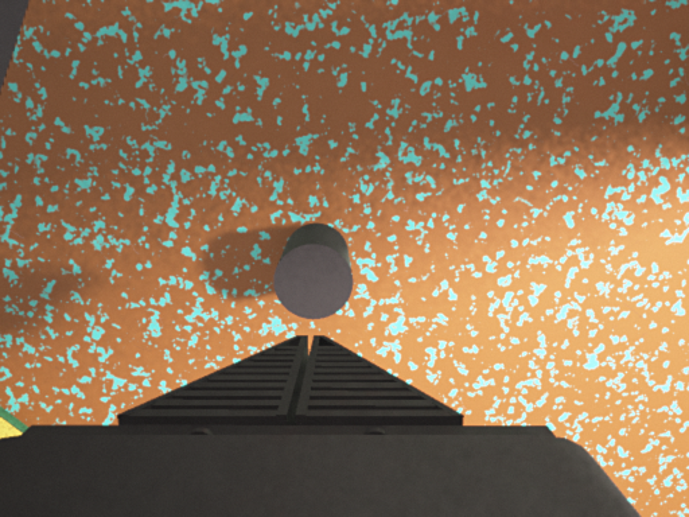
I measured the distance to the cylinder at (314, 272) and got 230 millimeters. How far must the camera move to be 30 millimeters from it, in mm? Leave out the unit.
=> 200
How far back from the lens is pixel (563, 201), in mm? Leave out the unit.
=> 285
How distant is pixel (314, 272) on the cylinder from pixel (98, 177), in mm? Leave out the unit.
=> 156
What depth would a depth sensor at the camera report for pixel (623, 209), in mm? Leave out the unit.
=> 287
